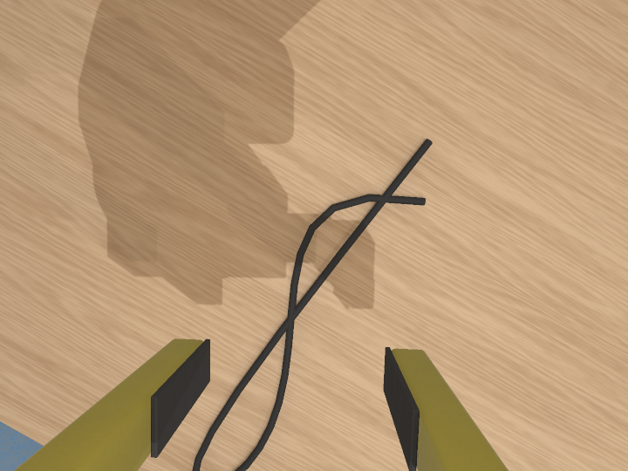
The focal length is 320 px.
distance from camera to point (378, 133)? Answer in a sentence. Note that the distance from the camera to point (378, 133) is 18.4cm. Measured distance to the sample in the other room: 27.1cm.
The distance between the lens and point (378, 133) is 18.4cm.

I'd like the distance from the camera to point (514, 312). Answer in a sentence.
Measured from the camera, point (514, 312) is 19cm away.

